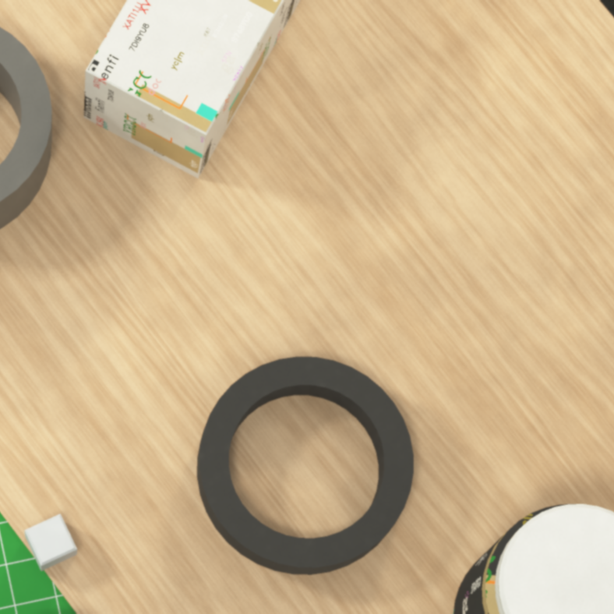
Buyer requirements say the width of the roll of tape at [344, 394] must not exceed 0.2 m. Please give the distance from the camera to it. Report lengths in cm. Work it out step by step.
Real size ~ 10.4 cm
Edge pixels: (212, 410), (395, 520)
Apparent size = sqrt((395 - 212)**2 + (520 - 410)**2) = 214 px
Focal length ~ 2660 px
Depth = focal length * real size / apparent size = 2660 * 10.4 / 214 = 129.3 cm
